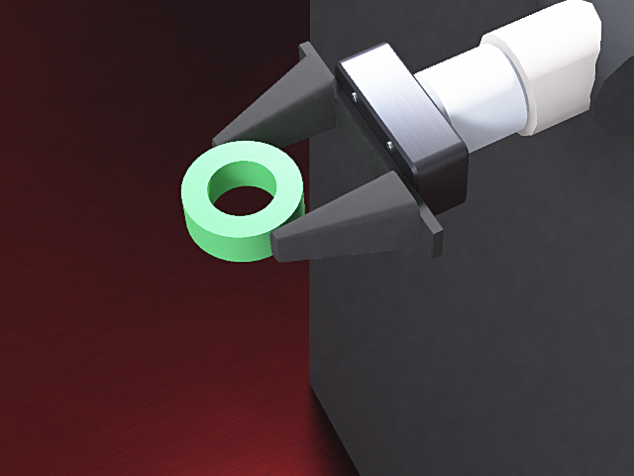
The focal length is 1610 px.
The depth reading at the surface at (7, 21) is 232 cm.
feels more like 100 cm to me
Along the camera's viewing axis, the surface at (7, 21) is 232 cm out.
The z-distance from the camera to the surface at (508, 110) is 76 cm.
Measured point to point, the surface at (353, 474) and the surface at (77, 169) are 58 cm apart.
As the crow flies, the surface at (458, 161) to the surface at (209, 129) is 149 cm.
